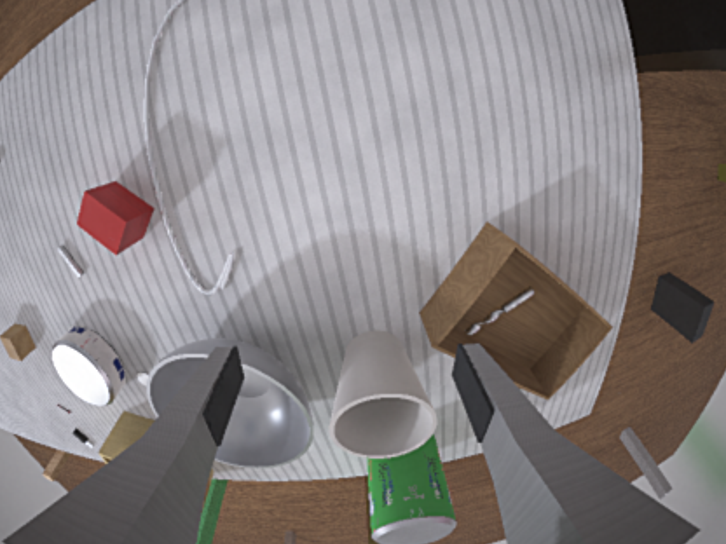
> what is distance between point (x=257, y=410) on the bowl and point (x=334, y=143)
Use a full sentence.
The 3D distance between point (x=257, y=410) on the bowl and point (x=334, y=143) comes to 23.9 centimeters.
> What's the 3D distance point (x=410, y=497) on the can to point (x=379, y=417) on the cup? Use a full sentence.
The 3D distance between point (x=410, y=497) on the can and point (x=379, y=417) on the cup comes to 8.1 centimeters.
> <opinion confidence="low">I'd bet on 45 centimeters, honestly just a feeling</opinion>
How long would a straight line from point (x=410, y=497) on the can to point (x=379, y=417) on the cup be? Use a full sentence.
The direct distance between point (x=410, y=497) on the can and point (x=379, y=417) on the cup works out to 8.1 centimeters.
